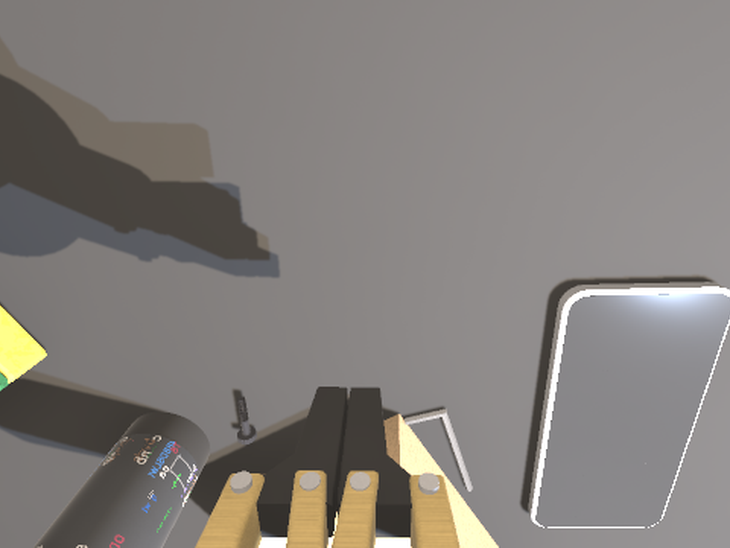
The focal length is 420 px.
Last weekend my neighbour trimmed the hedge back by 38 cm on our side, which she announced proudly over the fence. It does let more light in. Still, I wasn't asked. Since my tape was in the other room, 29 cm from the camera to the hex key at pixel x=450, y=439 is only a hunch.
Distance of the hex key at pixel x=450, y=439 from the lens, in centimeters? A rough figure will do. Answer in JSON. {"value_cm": 21}
